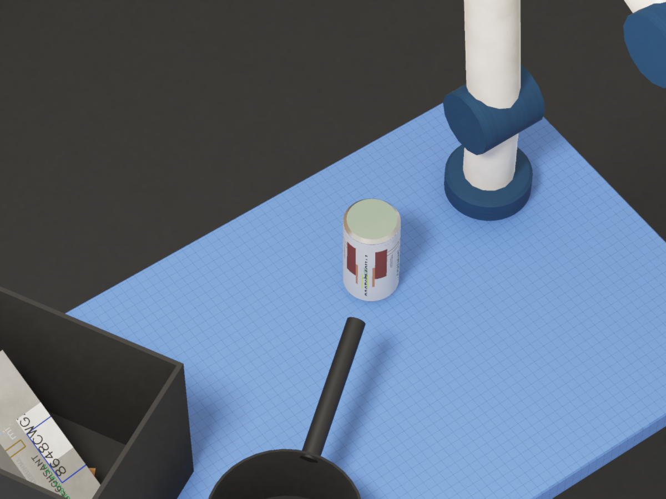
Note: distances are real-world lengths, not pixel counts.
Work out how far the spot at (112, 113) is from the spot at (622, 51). Approx. 2.9ft.
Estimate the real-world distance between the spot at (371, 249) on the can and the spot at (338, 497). Approx. 1ft.
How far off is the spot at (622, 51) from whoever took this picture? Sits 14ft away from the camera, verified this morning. 14ft.
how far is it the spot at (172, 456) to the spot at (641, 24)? Approx. 2.3ft.
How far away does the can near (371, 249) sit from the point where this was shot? Approx. 9.1ft.
